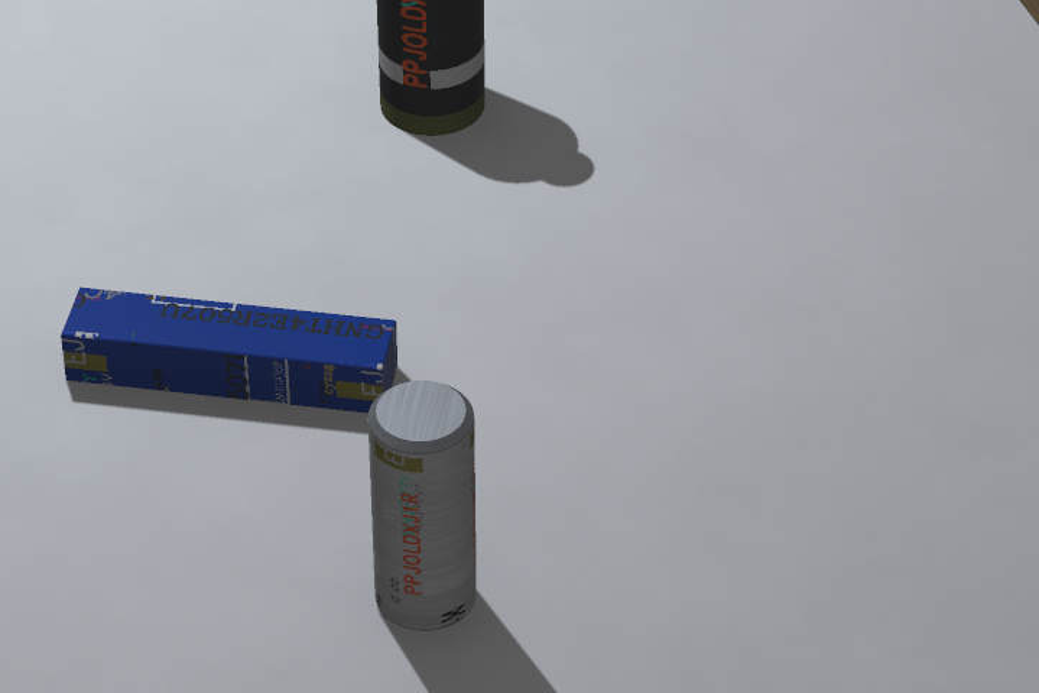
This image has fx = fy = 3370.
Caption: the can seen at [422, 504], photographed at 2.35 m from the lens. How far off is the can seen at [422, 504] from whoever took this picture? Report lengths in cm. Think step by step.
Depth = 235.0 cm (from the question)
Answer: 235.0 cm
